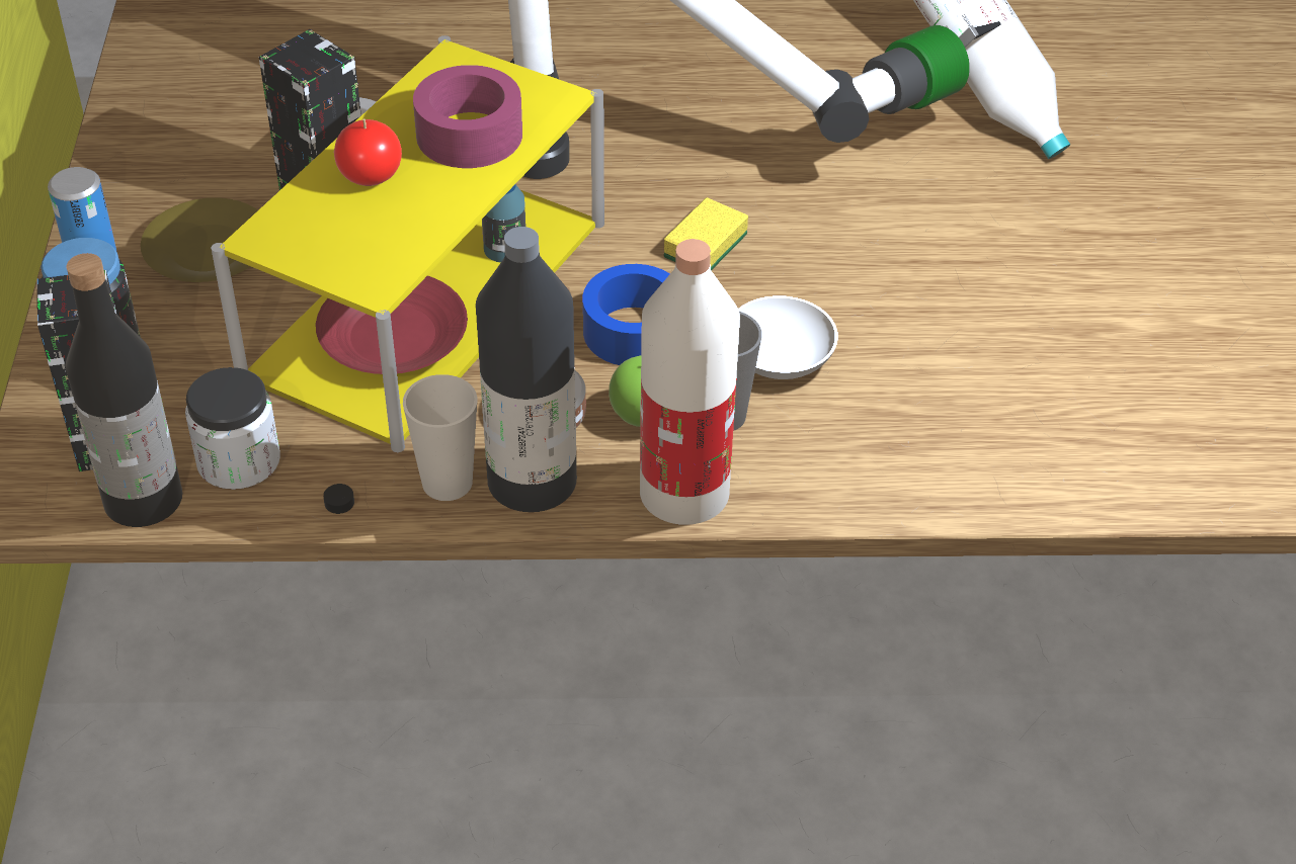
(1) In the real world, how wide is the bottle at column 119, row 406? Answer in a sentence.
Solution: The bottle at column 119, row 406 measures 7 cm across.
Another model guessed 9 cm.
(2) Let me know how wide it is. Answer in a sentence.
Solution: In reality, the bottle at column 119, row 406 is 7 cm wide.
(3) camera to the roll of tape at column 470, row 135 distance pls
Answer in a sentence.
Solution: The roll of tape at column 470, row 135 sits 200 cm from the camera.
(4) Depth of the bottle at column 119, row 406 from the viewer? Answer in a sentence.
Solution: Relative to the camera, the bottle at column 119, row 406 sits at a depth of 182 cm.
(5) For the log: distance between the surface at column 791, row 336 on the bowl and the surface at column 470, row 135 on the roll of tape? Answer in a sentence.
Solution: As the crow flies, the surface at column 791, row 336 on the bowl to the surface at column 470, row 135 on the roll of tape is 40 cm.
